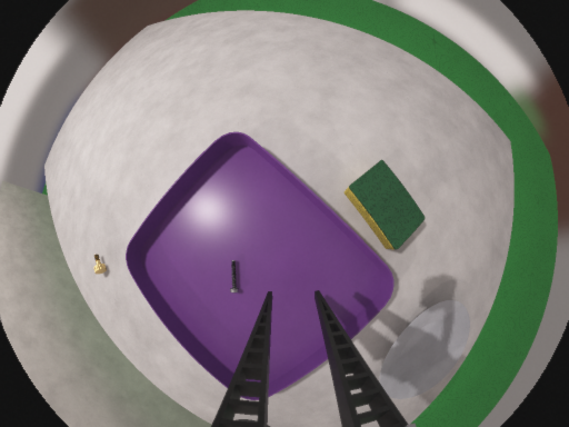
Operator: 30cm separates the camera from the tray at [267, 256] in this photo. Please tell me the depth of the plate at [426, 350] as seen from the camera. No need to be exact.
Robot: approx. 24cm
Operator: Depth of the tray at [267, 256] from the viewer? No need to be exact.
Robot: 30cm
